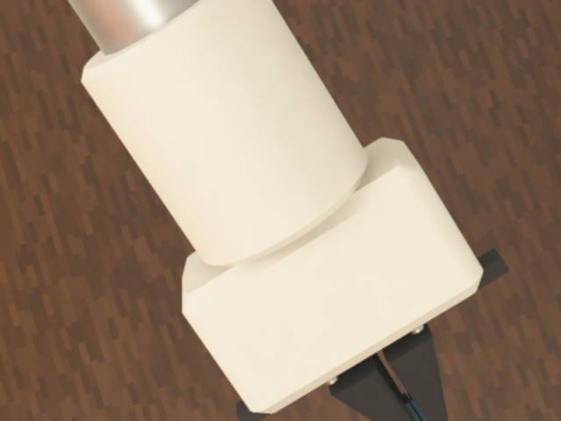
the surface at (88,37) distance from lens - 163 cm
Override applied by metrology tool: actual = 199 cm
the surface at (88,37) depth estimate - 199 cm
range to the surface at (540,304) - 189 cm
